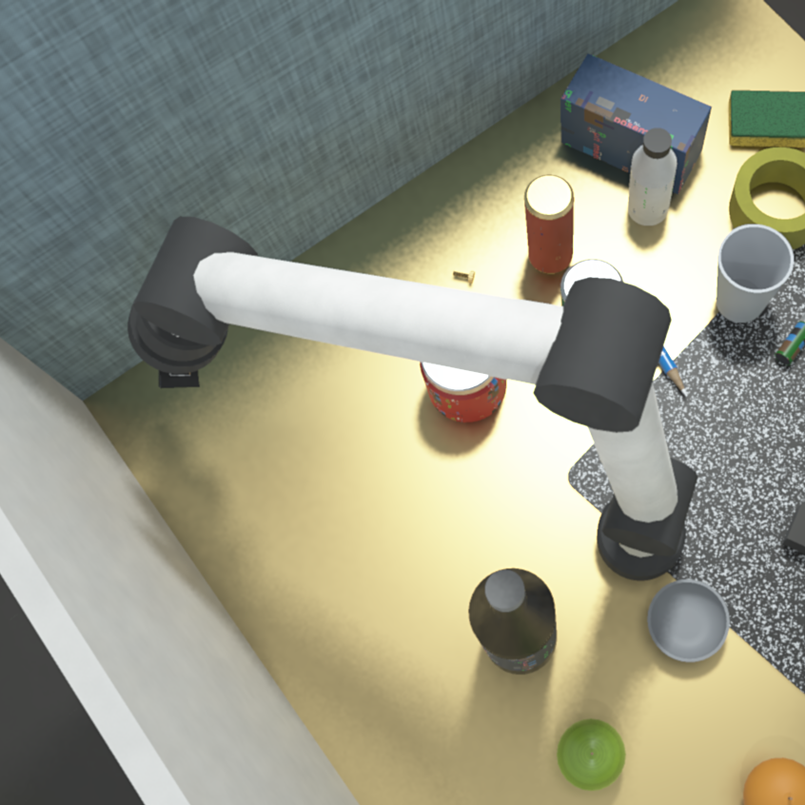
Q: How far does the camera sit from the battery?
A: about 1.179 meters
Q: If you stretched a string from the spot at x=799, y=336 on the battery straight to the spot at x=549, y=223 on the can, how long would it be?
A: about 0.306 meters
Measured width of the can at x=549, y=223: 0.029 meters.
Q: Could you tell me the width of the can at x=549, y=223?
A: 0.029 meters
